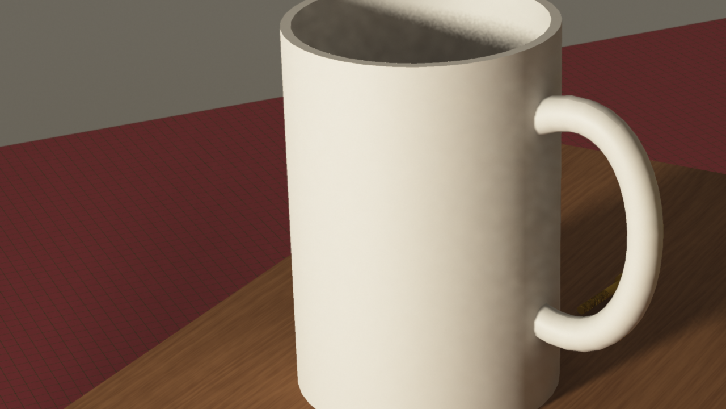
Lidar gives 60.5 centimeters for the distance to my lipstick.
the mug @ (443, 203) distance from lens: 55.4 centimeters
